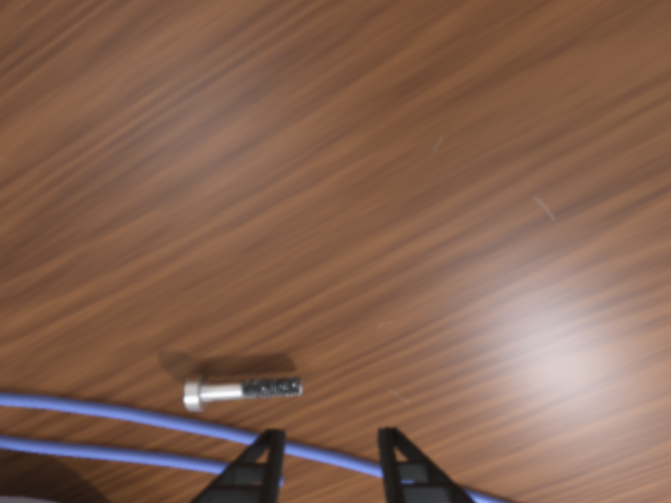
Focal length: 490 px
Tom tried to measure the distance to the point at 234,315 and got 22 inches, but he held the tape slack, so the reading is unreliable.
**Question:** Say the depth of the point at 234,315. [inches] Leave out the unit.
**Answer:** 9.4

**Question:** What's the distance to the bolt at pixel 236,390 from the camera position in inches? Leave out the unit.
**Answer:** 9.5

